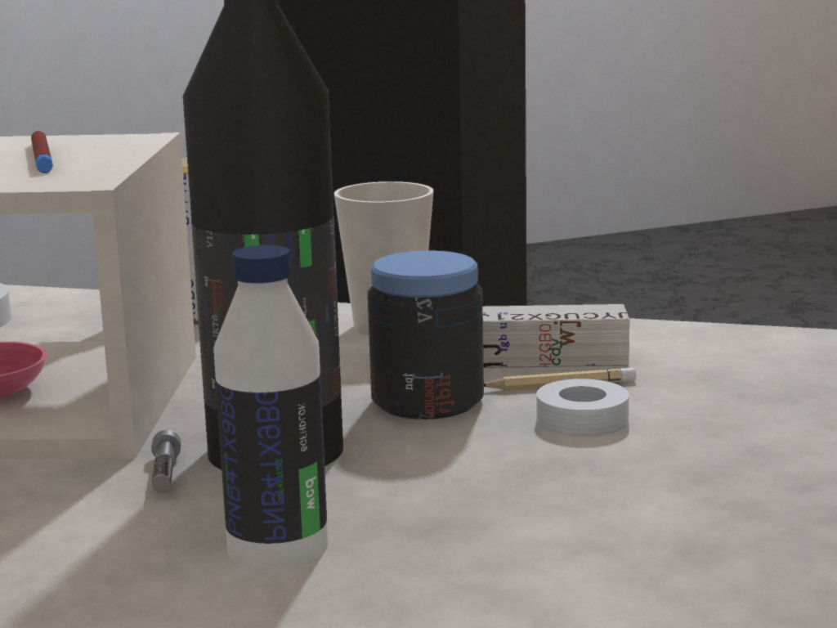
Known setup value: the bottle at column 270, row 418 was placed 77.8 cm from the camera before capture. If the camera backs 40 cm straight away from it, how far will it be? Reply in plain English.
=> Going by the figure you gave, it's 117.8 cm.
